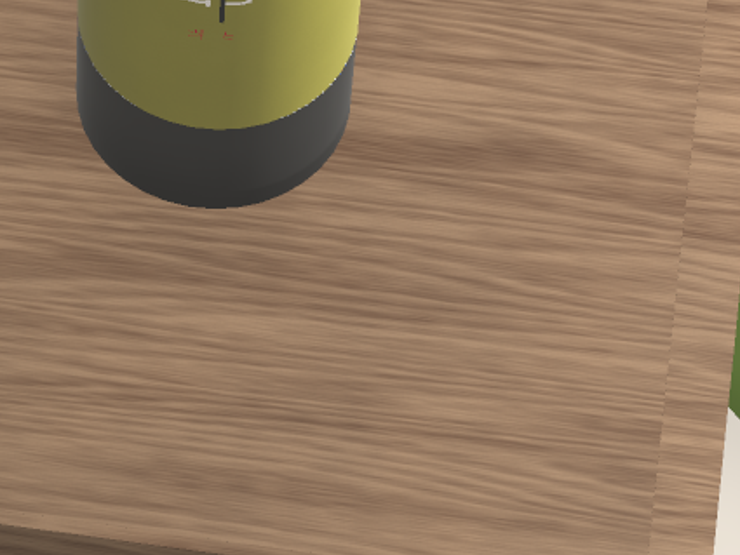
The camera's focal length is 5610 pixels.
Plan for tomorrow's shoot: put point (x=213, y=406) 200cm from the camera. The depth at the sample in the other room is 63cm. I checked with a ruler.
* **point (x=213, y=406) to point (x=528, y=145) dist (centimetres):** 12
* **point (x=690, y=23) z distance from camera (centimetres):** 157
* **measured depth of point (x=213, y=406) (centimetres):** 150
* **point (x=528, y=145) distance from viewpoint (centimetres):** 155
